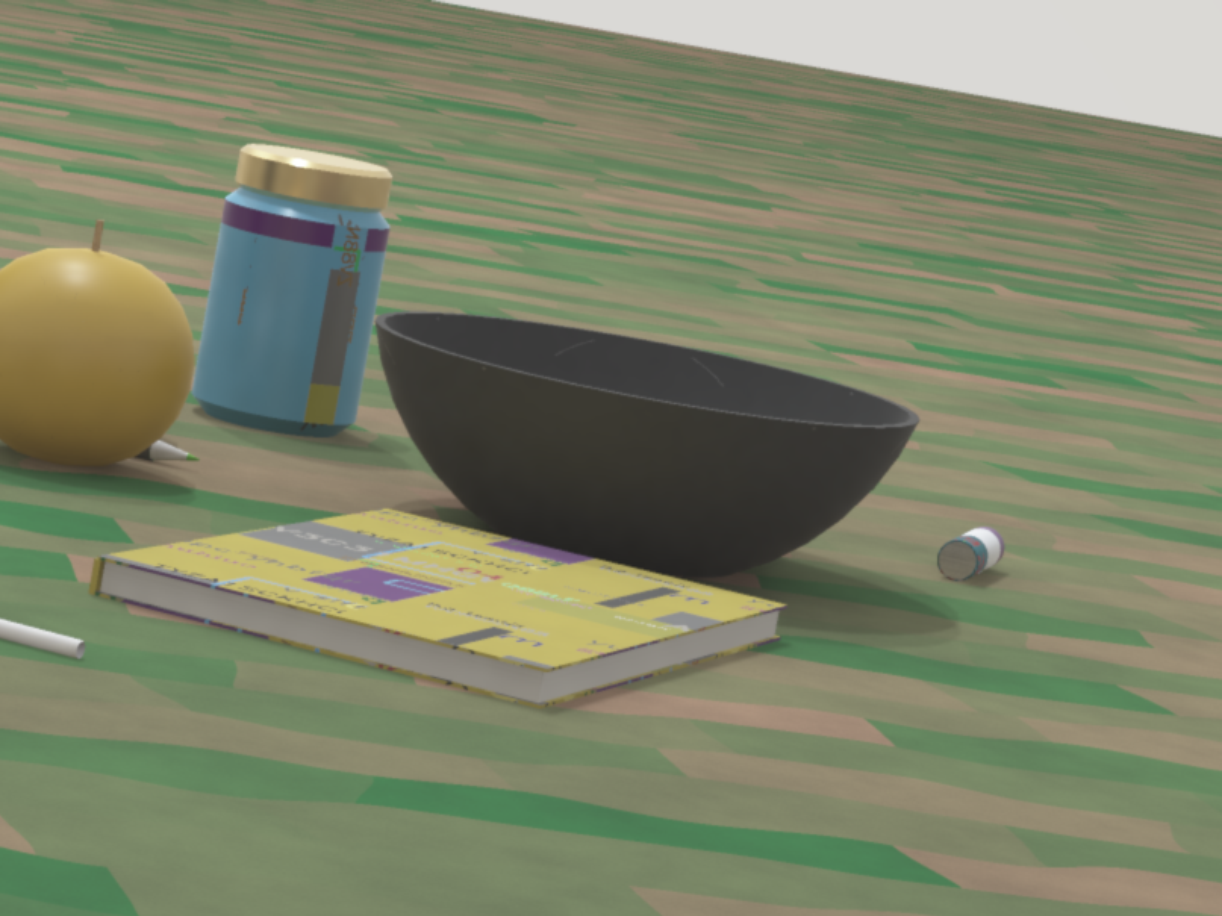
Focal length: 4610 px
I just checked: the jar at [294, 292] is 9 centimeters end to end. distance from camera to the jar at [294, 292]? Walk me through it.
Real size = 9.0 cm, as given
Opposite edges: (269, 430), (317, 154)
Apparent size = sqrt((317 - 269)^2 + (430 - 154)^2) = 280 px
Depth = focal length * real size / apparent size = 4610 * 9.0 / 280 = 148.2 cm
